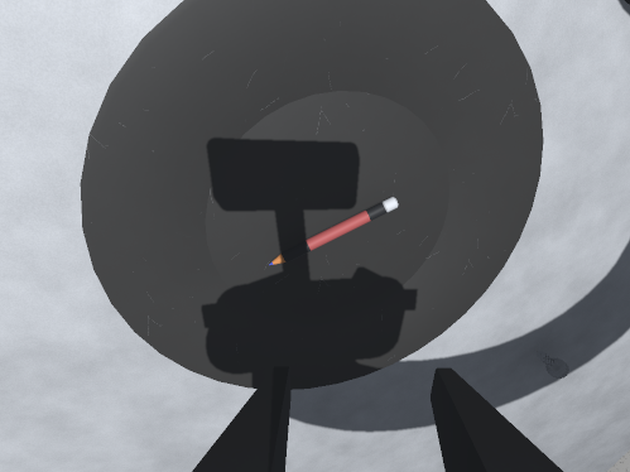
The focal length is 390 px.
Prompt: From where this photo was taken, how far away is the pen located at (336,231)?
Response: 9.1 in

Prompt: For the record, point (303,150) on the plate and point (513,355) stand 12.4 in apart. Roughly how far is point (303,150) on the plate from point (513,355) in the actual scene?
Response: 12.4 in

